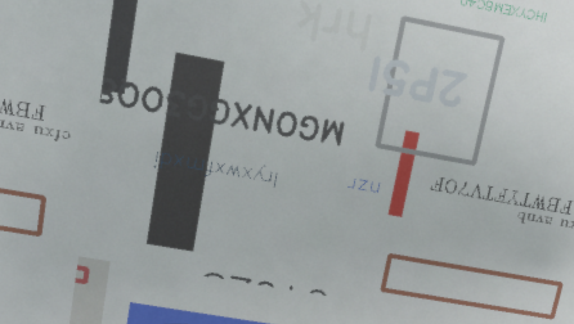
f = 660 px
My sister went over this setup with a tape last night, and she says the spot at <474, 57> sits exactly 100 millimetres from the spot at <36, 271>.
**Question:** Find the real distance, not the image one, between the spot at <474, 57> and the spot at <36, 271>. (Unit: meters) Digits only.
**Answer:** 0.1

